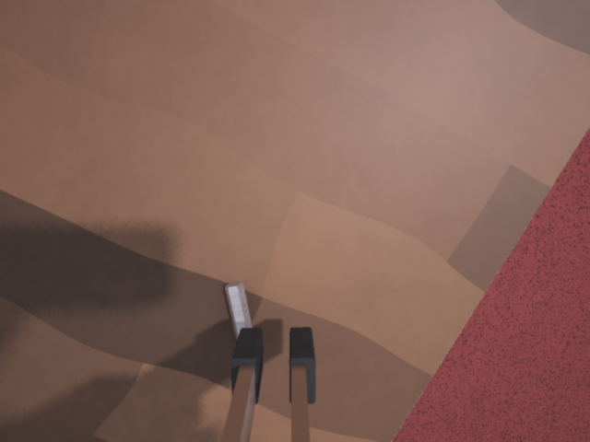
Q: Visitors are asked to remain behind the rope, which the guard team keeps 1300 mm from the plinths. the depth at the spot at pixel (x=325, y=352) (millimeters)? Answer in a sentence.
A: The spot at pixel (x=325, y=352) sits about 146 mm away.
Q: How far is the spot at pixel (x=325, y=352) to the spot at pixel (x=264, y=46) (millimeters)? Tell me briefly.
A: Around 128 mm.
